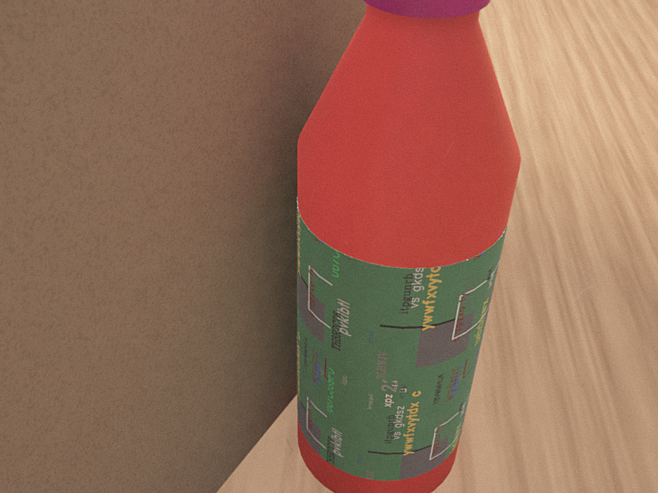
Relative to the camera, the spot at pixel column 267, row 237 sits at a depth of 220 mm.
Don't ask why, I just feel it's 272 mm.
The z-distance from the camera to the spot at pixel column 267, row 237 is 220 mm.
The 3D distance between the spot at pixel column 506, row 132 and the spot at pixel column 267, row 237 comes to 77 mm.
